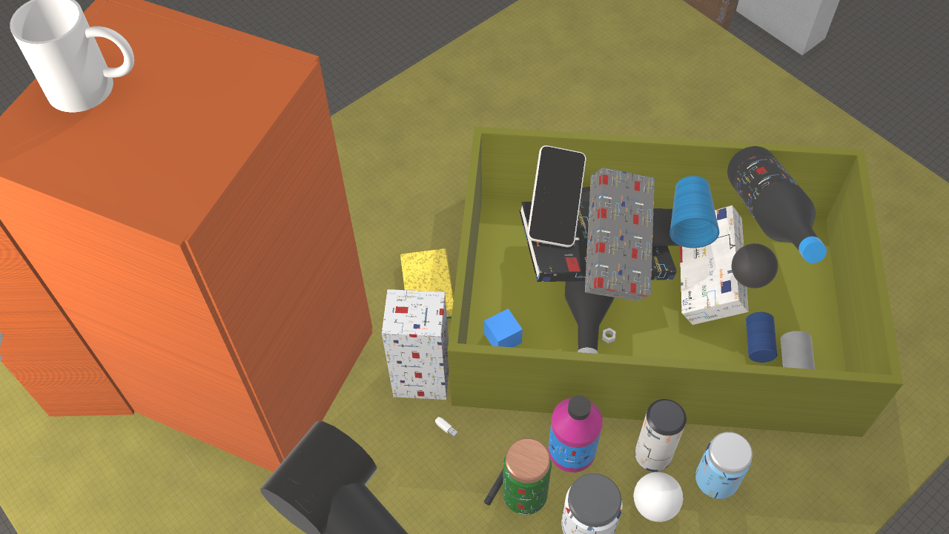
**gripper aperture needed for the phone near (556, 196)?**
7 centimeters.

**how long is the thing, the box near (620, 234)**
19 centimeters.

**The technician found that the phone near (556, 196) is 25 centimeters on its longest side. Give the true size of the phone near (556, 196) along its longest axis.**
25 centimeters.

